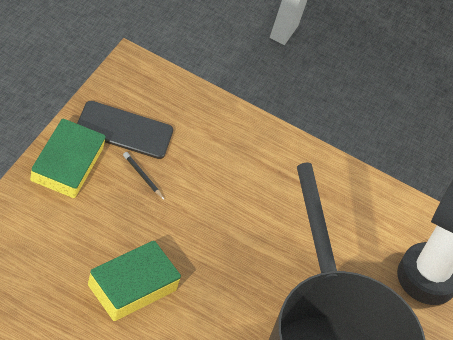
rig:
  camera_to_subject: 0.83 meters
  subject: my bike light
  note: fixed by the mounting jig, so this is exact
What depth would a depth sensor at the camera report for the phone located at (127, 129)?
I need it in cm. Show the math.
Actual size: about 14.2 cm
Endpoints: (80, 115), (168, 143)
Size in the image = sqrt((168 - 80)^2 + (143 - 115)^2) = 92 px
Focal length: about 1170 px
Distance = focal length * actual size / size in the image = 1170 * 14.2 / 92 = 180.6 cm
